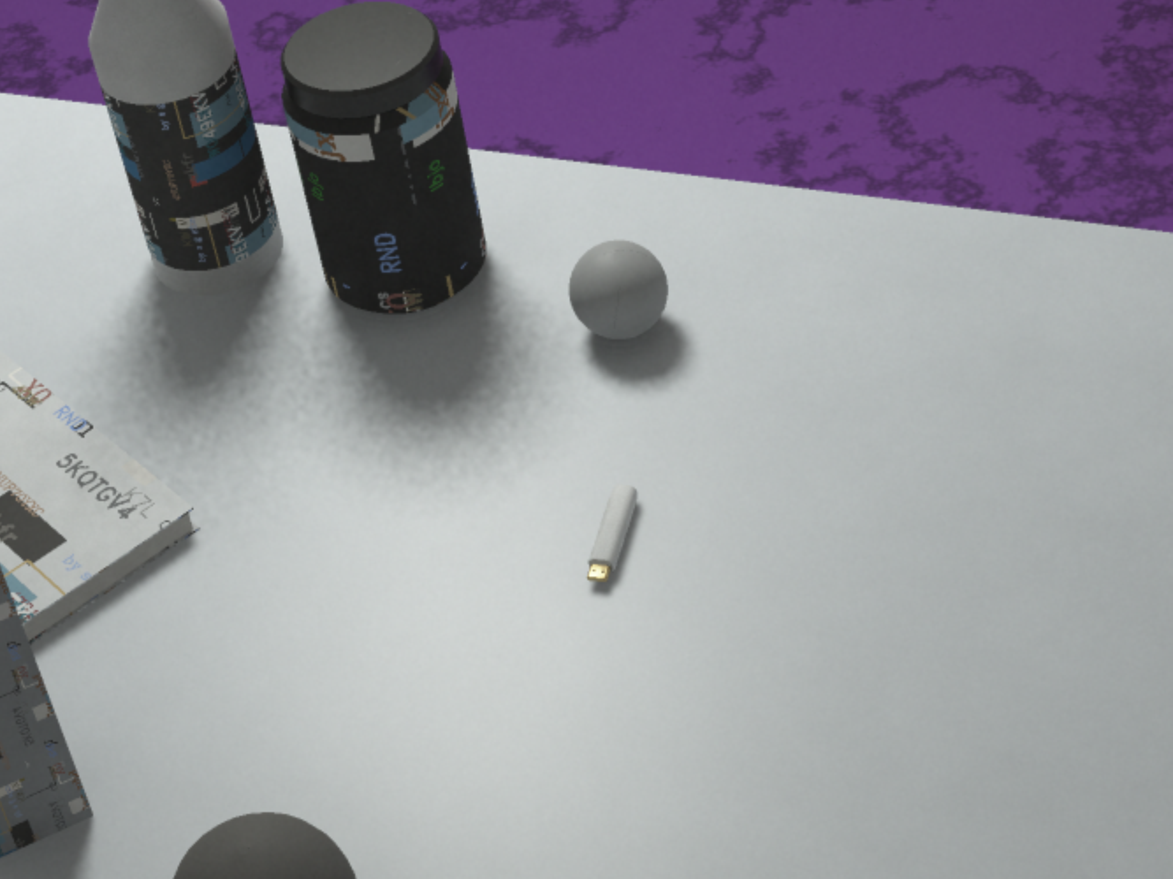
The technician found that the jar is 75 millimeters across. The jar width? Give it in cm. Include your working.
Physical span ≈ 7.5 cm (given)
There's nothing to calculate: the width is 7.5 cm.
